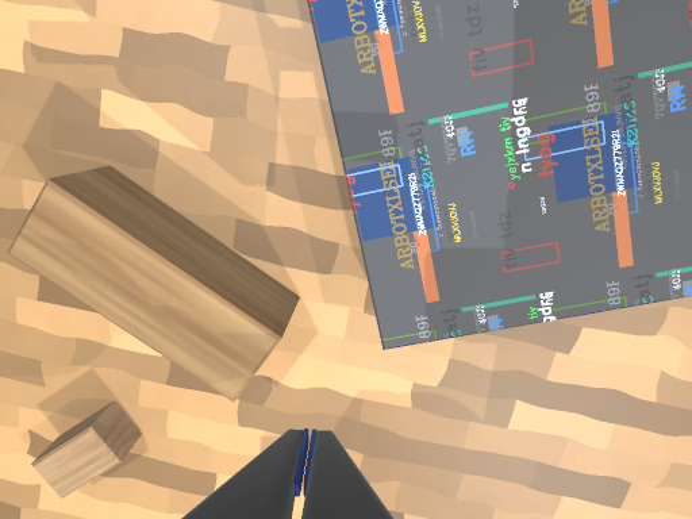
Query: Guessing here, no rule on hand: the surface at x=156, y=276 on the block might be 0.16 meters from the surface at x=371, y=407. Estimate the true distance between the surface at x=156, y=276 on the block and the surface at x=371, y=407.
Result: 0.111 meters
